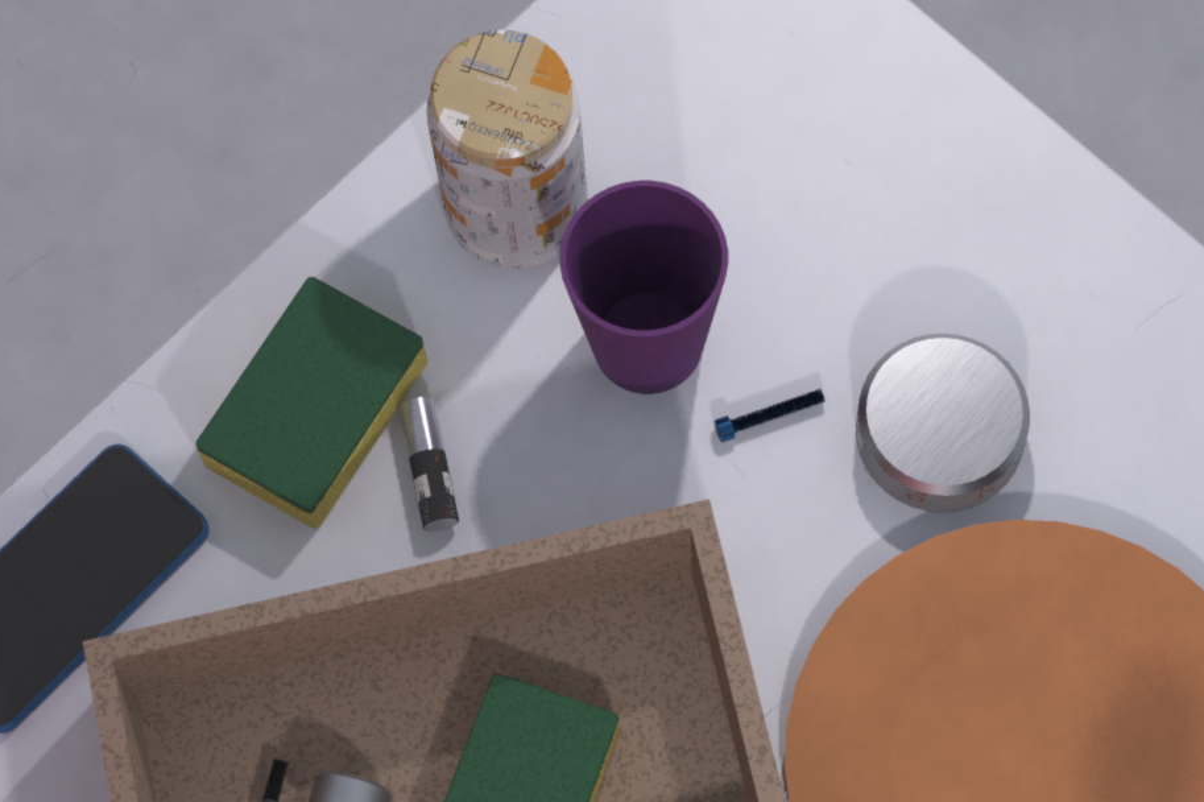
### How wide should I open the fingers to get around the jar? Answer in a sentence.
In reality, the jar is 0.07m wide.

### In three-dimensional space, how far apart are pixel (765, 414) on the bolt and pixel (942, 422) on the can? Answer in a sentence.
Between pixel (765, 414) on the bolt and pixel (942, 422) on the can, the distance is 0.09m.

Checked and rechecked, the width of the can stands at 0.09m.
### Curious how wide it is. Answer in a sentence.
In reality, the can is 0.09m wide.

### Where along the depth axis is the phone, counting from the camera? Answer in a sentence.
The distance between the lens and the phone is 1.69m.

